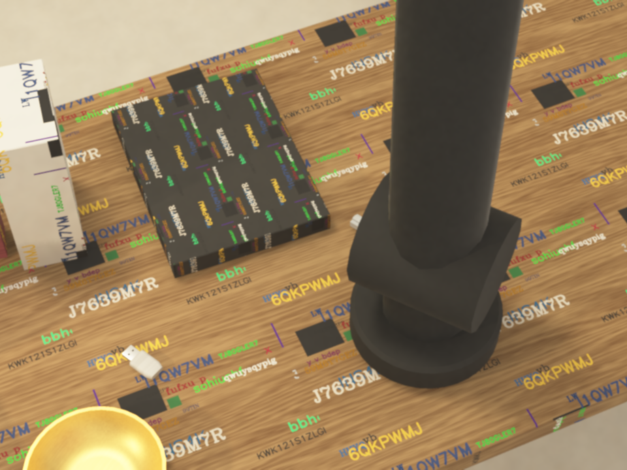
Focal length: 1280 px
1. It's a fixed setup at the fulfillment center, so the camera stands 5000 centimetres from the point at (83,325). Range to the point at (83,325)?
I think there's been a mix-up: it looks like 117.2 centimetres, not 5000 centimetres.
